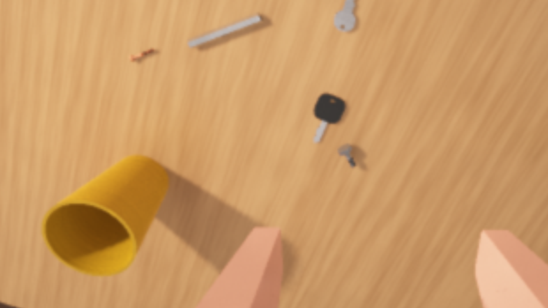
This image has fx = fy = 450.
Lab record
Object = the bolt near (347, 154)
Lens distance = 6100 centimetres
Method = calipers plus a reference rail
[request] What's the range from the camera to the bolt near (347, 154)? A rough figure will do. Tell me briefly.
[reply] That 6100 centimetres doesn't fit this picture. I'd estimate 43 centimetres.
